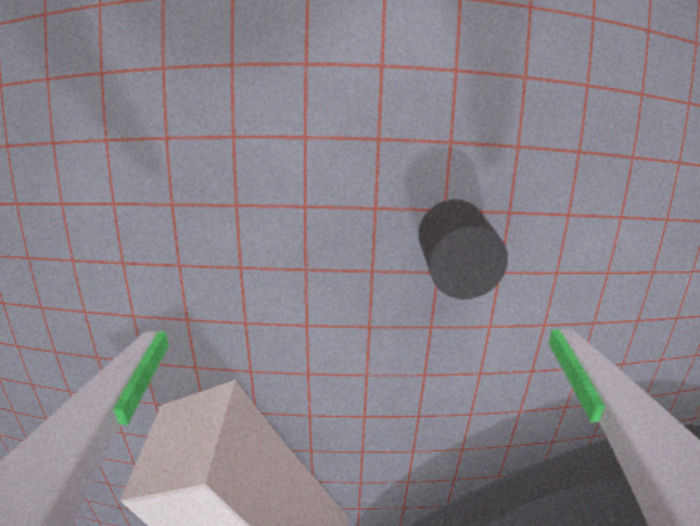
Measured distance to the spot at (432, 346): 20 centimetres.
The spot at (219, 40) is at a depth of 14.6 centimetres.
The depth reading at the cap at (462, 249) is 15 centimetres.
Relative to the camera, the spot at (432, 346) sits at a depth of 20 centimetres.
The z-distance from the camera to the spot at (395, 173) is 16.7 centimetres.
